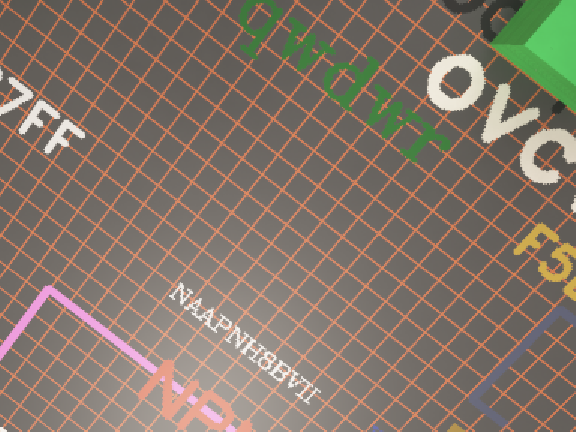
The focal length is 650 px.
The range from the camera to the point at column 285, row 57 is 206 millimetres.
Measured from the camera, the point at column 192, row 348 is 235 millimetres away.
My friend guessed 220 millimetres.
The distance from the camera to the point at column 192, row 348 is 235 millimetres.
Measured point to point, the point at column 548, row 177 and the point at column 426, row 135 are 40 millimetres apart.
